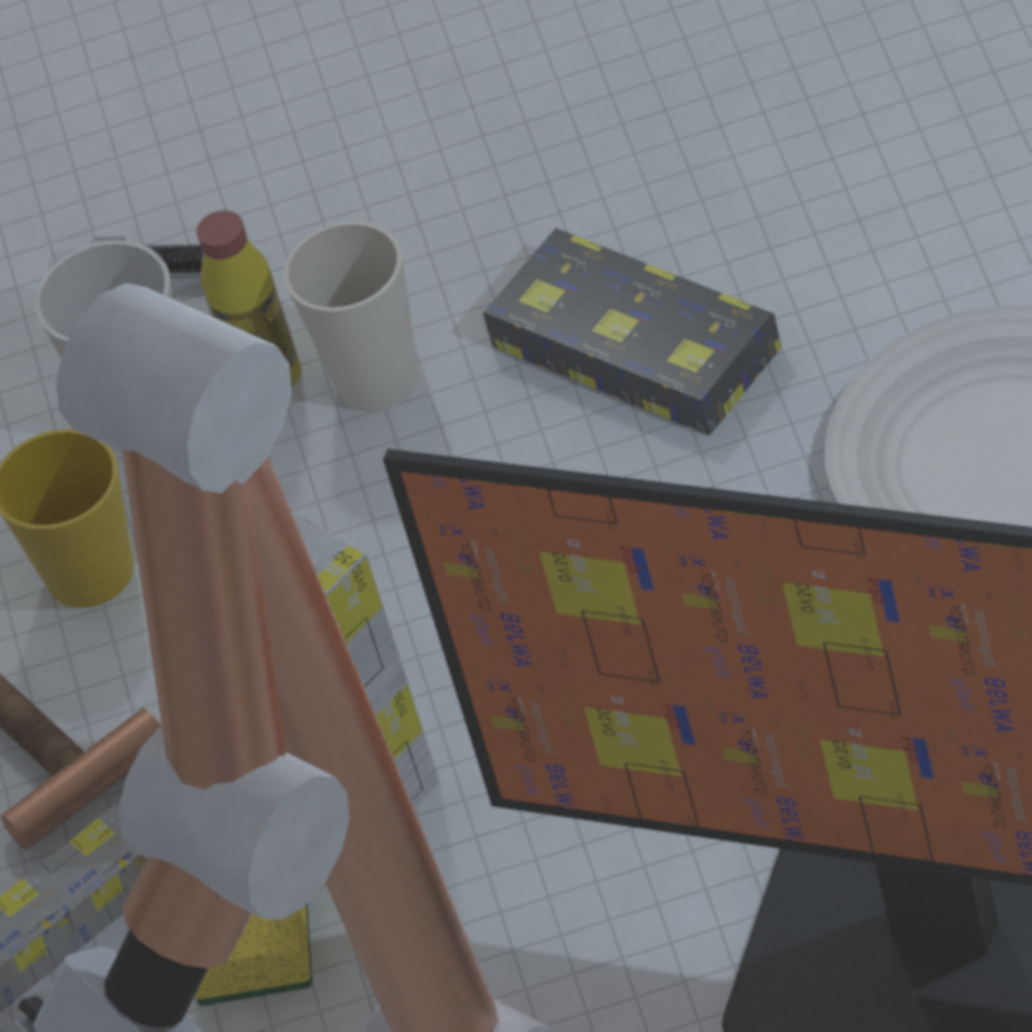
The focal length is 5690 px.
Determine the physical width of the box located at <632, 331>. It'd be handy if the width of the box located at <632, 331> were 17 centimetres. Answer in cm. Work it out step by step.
Distance from the camera: about 356.8 cm
Edges: (606, 393), (657, 268)
Size in pixels = sqrt((657 - 606)^2 + (393 - 268)^2) = 135 px
Real size = distance from the camera * size in pixels / focal length = 356.8 * 135 / 5690 = 8.5 cm
